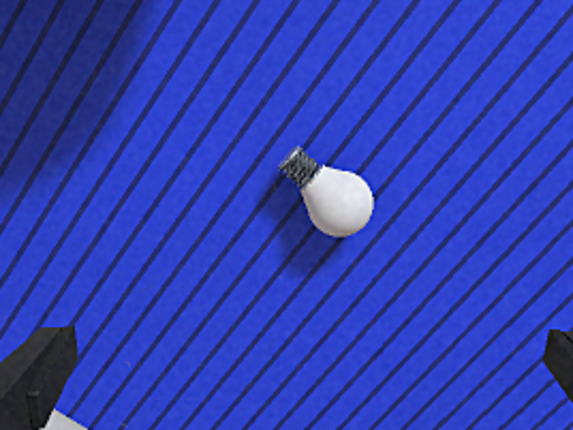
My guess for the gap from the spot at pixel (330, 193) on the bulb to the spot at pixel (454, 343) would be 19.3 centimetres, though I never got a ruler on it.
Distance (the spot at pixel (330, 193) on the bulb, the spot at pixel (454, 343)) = 9.3 centimetres
